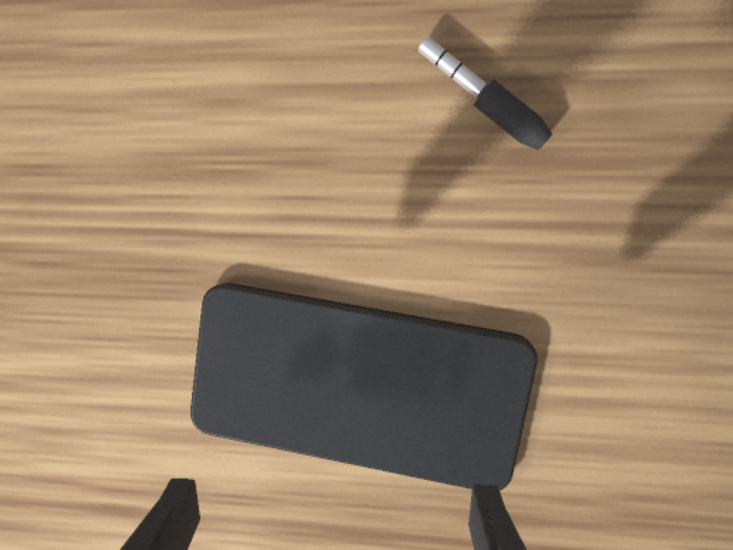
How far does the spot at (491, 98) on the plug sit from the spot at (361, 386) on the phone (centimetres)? 12.3
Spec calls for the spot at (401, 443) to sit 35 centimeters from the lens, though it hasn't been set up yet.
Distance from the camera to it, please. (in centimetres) 19.7
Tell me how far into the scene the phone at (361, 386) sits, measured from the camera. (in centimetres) 19.6
